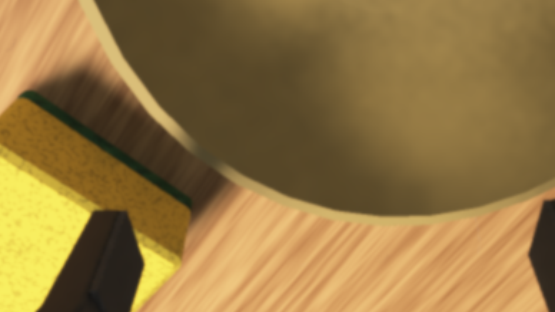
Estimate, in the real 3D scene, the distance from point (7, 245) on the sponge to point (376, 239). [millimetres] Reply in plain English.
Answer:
Around 127 mm.
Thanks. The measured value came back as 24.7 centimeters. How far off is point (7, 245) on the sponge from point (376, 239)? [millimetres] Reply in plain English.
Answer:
No need to estimate: it's 247 mm.
